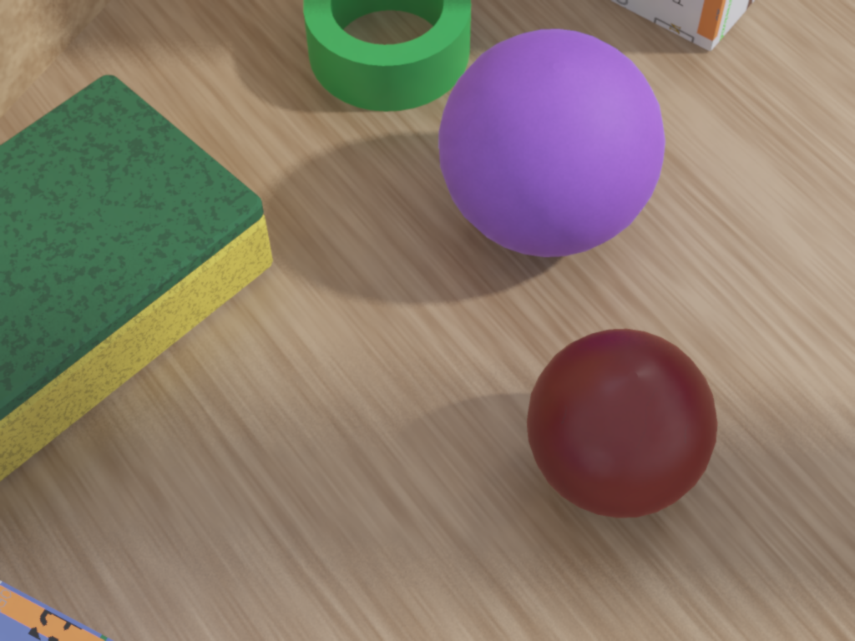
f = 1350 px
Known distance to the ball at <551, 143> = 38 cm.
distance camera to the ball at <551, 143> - 38 cm
